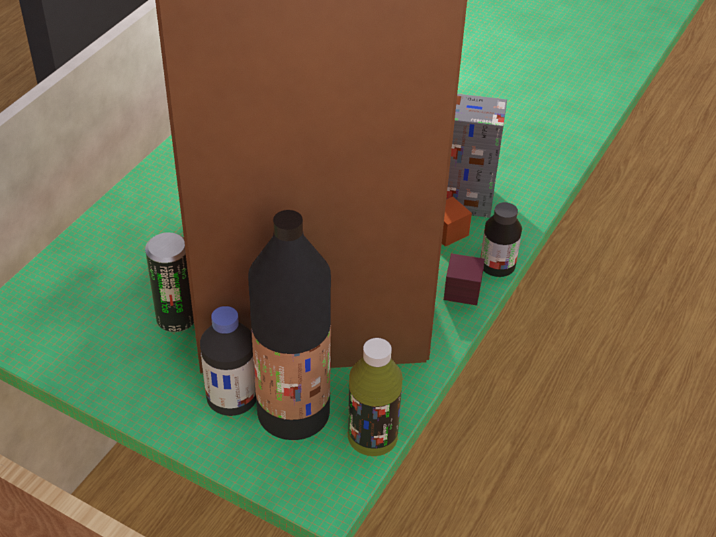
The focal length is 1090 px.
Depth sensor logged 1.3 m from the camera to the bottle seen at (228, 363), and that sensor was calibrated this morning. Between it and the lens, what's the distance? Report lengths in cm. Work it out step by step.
Depth = 130.0 cm (from the question)
There's nothing to calculate: the depth is 130.0 cm.
